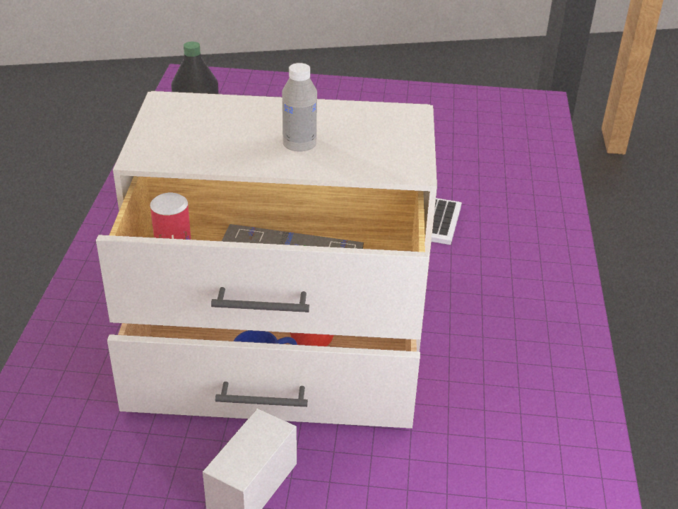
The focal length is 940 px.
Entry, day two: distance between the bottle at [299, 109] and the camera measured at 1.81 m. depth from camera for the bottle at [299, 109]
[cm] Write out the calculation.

Depth ≈ 181.0 cm, as given
So the depth is 181.0 cm.
